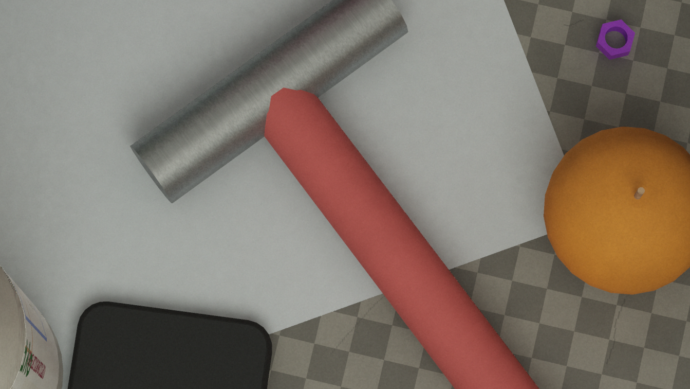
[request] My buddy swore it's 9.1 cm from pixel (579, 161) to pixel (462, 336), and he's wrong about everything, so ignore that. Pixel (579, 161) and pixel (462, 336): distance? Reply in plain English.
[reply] Measured in 3D, the distance from pixel (579, 161) to pixel (462, 336) is 7.6 cm.
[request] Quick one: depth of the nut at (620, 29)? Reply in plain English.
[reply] The z-distance from the camera to the nut at (620, 29) is 91.3 cm.
